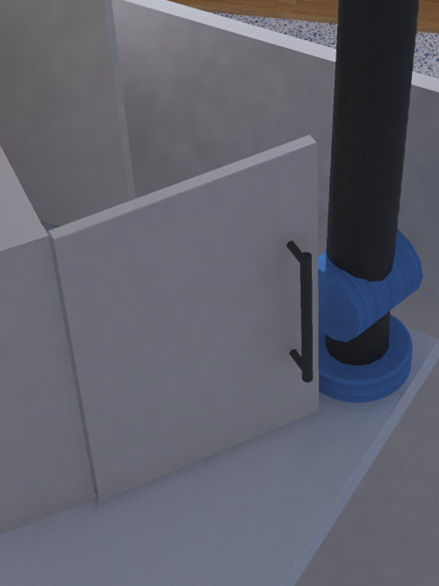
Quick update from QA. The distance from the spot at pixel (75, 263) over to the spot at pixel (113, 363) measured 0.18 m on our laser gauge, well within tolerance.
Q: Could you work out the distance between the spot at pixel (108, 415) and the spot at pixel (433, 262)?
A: Straight line: 0.59 m.
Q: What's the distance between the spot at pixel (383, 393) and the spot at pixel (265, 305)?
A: It comes to 0.28 m.
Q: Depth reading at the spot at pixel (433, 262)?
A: 2.24 m from the camera.
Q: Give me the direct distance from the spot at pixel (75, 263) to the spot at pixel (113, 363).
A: From what you told me, 0.18 m.
